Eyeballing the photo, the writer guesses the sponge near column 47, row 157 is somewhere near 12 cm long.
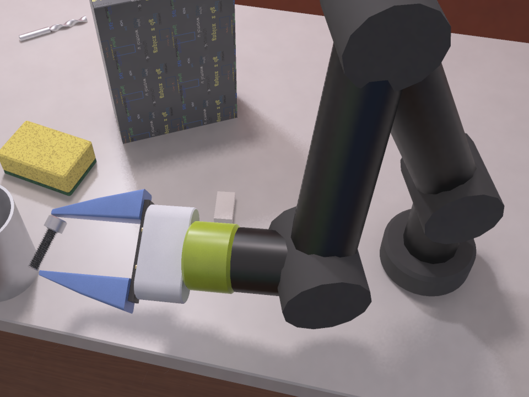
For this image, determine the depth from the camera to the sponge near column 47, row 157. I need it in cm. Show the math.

True size ≈ 10.4 cm
Edges: (6, 142), (88, 171)
Size in the image = √((88 - 6)² + (171 - 142)²) = 87 px
Focal length ≈ 670 px
Distance from the camera = focal length · true size / size in the image = 670 · 10.4 / 87 = 80.1 cm
